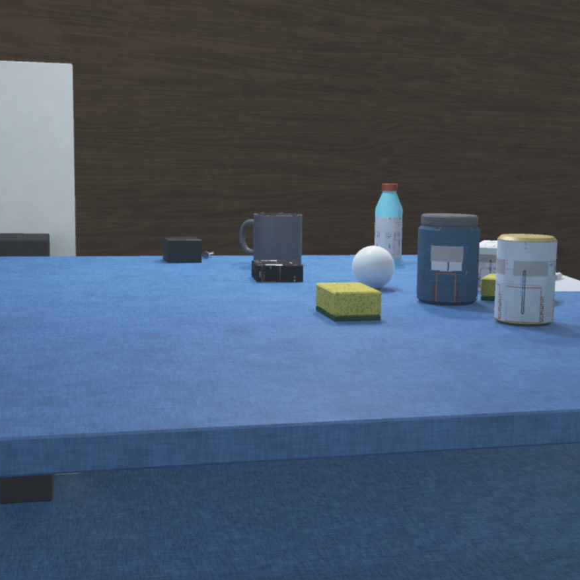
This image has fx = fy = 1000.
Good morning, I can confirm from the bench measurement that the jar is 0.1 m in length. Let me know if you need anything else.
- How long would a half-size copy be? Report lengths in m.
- That comes to 0.05 m.
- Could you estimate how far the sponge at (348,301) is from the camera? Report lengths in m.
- The sponge at (348,301) has a depth from the camera of 0.98 m.
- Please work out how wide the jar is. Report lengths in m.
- The width of the jar is 0.07 m.
